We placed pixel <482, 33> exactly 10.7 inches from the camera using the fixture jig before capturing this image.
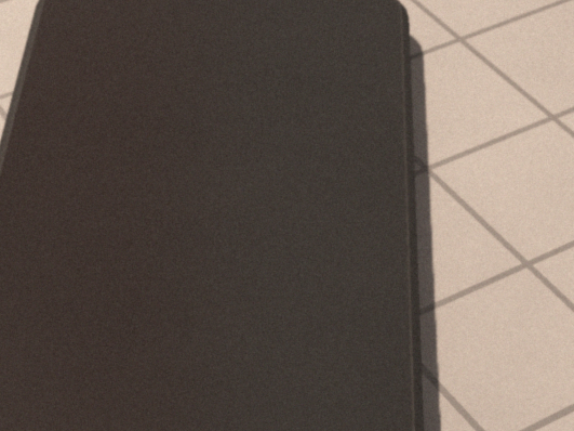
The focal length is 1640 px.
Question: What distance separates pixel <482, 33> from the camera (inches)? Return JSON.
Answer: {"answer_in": 10.7}

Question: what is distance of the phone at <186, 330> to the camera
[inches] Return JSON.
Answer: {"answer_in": 8.3}

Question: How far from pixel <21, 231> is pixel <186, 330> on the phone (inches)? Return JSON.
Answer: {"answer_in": 1.2}

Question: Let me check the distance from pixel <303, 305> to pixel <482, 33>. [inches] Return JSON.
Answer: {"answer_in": 3.1}

